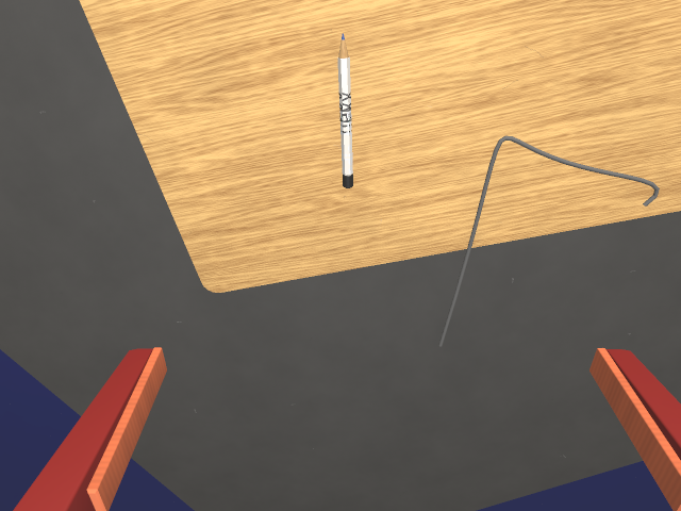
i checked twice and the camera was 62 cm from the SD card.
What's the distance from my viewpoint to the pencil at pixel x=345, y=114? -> 38.1 cm.
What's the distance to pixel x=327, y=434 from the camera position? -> 58.8 cm.
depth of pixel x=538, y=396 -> 55.7 cm.
